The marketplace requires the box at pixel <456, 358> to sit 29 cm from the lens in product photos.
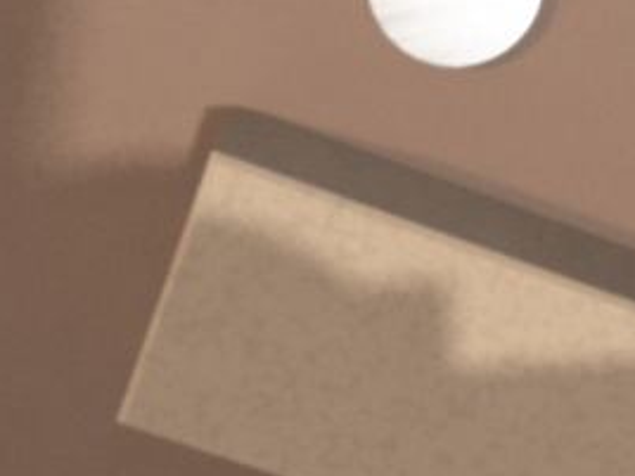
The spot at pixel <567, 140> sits 14.8 cm from the camera.
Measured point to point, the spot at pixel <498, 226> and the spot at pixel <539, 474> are 2.8 cm apart.
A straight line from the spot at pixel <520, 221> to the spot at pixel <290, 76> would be 3.2 cm long.
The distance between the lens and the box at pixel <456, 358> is 13.5 cm.
